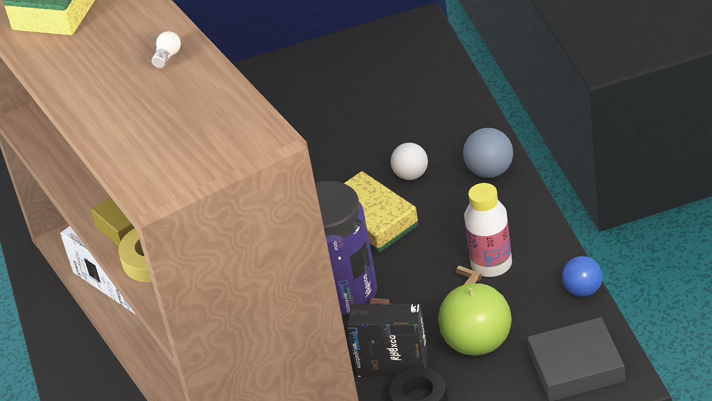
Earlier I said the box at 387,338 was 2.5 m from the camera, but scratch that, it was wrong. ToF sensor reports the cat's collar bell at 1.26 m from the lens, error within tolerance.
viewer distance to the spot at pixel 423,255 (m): 2.16
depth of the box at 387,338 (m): 2
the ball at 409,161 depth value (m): 2.23
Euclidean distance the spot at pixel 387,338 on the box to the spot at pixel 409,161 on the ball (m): 0.3
